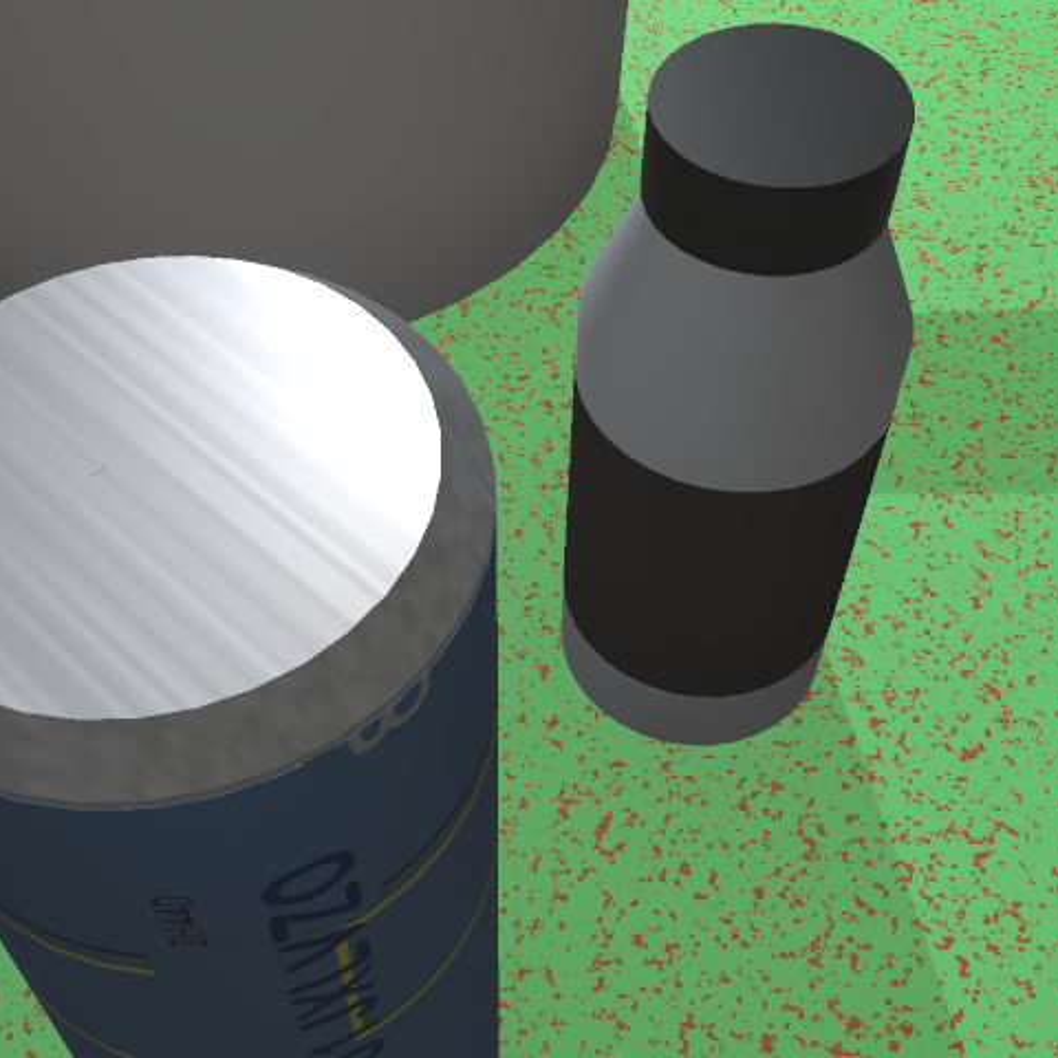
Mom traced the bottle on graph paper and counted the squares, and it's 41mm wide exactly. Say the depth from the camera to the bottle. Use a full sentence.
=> The scene depth at the bottle is 189mm.
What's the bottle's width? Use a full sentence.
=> Width-wise, the bottle comes in at 41mm.
